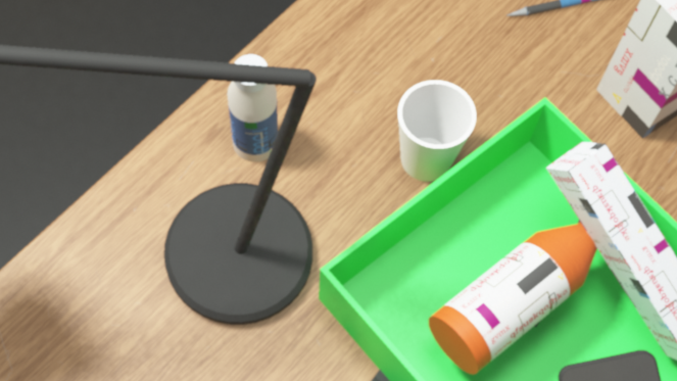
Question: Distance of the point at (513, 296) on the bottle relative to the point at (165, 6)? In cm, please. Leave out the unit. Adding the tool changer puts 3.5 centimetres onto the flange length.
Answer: 132.7

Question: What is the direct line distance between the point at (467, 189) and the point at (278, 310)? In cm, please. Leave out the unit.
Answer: 21.3

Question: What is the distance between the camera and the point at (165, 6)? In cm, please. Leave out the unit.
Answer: 205.3

